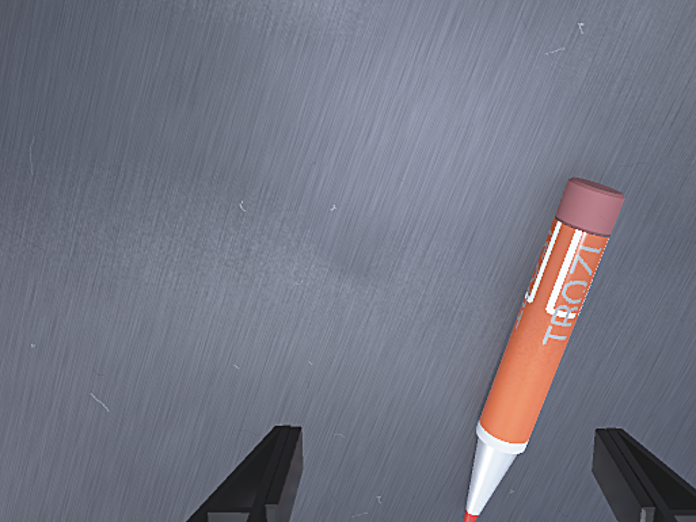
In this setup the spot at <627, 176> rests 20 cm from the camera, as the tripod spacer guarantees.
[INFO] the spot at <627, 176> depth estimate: 20 cm
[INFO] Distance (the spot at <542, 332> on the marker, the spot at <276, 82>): 10.8 cm
